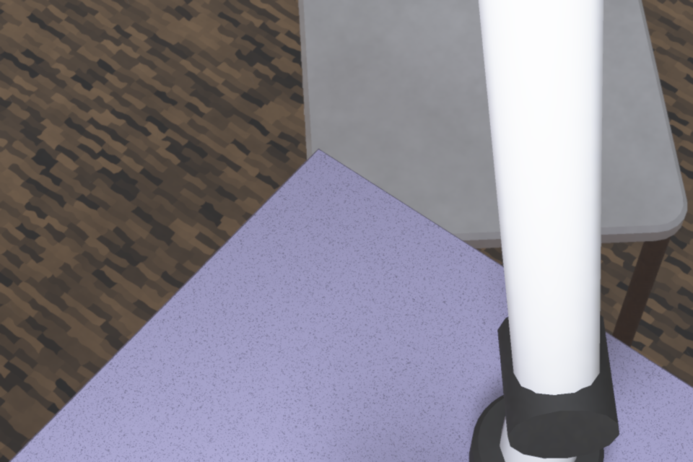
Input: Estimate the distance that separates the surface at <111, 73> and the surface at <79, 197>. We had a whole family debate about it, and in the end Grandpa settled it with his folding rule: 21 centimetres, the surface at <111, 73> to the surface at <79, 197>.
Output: 21 centimetres.
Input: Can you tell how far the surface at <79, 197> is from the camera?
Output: Approximately 189.3 centimetres.
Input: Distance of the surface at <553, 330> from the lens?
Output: Approximately 69.9 centimetres.
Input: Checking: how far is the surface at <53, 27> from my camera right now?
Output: Approximately 205.3 centimetres.
